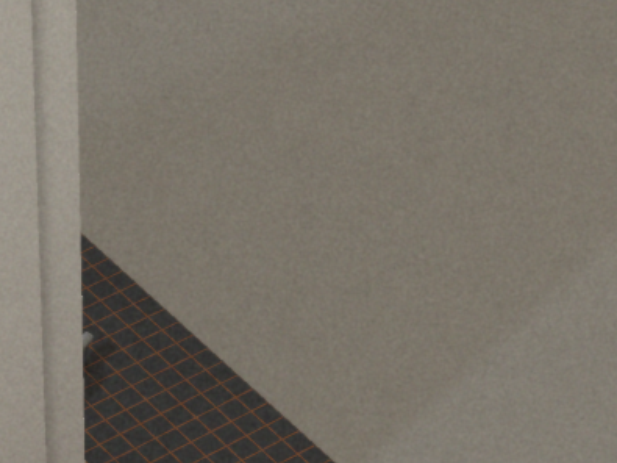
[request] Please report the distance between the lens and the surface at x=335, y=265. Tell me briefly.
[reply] The depth is 2.43 meters.
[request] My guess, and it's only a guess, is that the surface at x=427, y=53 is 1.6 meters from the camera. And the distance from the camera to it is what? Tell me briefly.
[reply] The camera is 2.68 meters from the surface at x=427, y=53.
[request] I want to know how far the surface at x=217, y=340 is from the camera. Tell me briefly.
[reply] Close to 2.34 meters.
